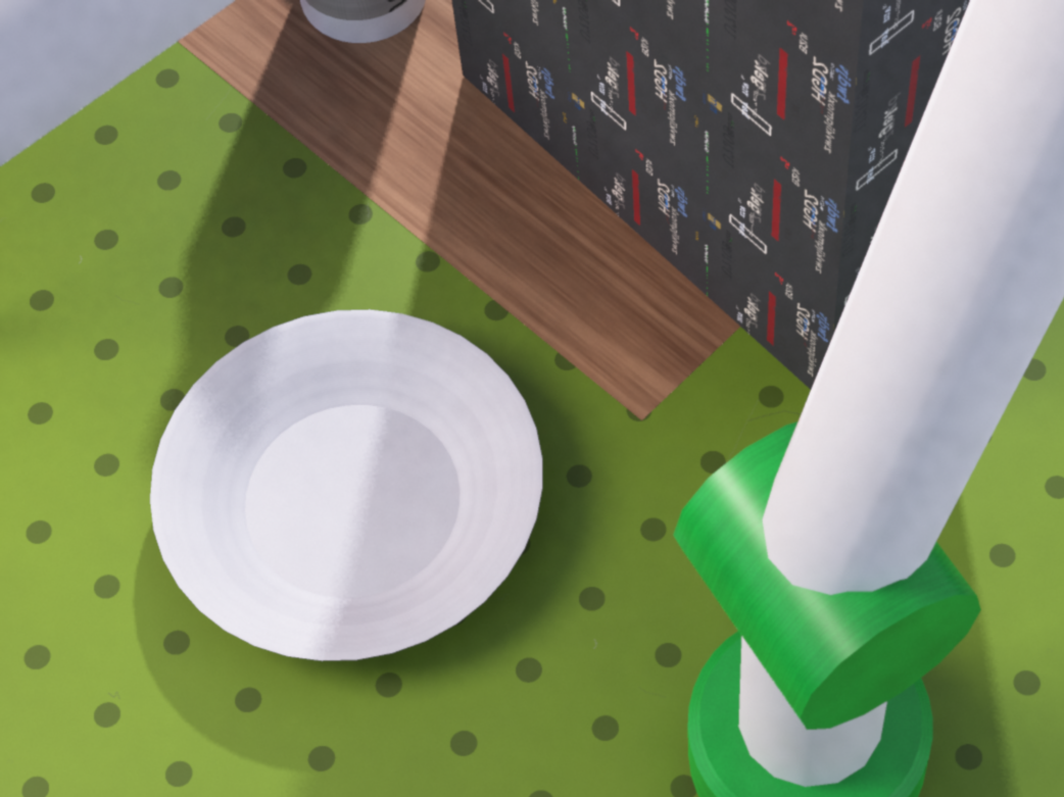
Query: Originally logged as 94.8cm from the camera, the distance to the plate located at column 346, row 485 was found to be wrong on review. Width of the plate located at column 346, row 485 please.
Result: That'd be about 14.1cm.
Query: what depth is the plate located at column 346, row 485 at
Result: It's 90.6cm away.
